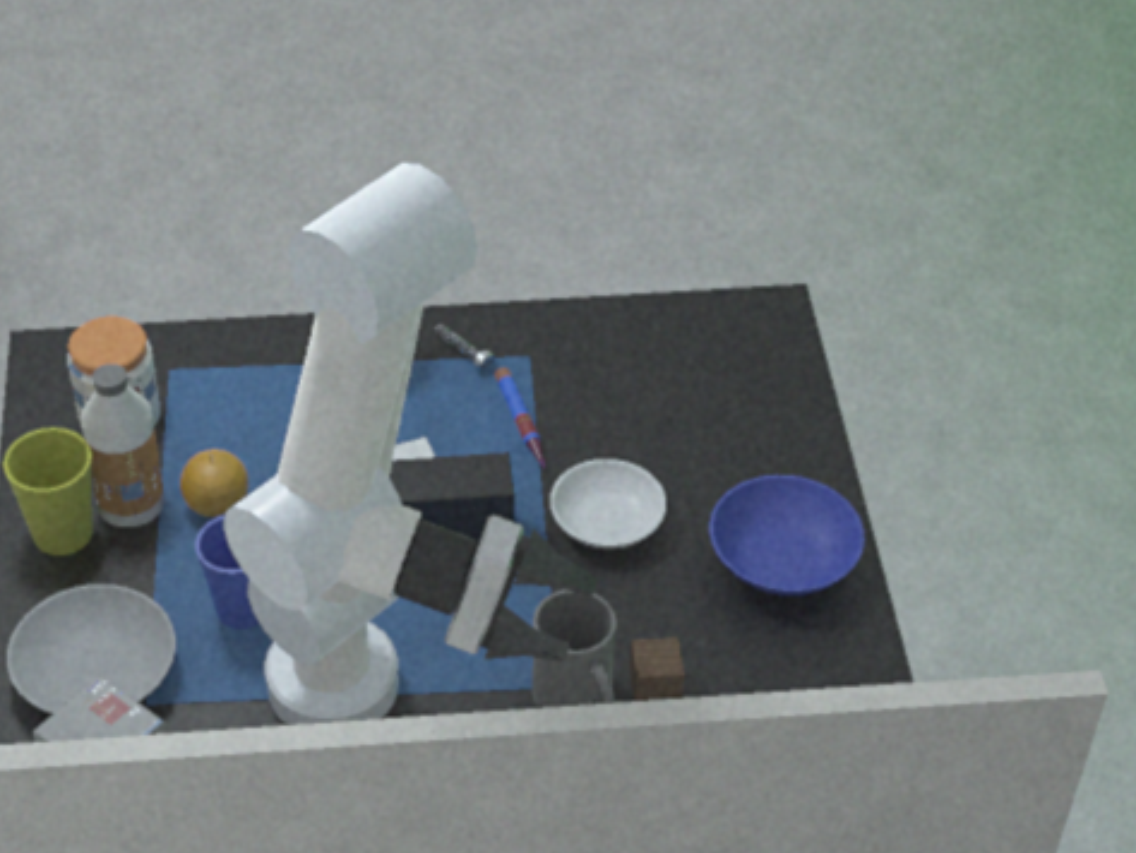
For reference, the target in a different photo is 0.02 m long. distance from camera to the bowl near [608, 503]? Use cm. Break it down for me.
True size ≈ 10.7 cm
Edge pixels: (551, 503), (664, 503)
Size in the image = 664 − 551 = 113 px
Focal length ≈ 2250 px
Distance = focal length × true size / size in the image = 2250 × 10.7 / 113 = 213.1 cm
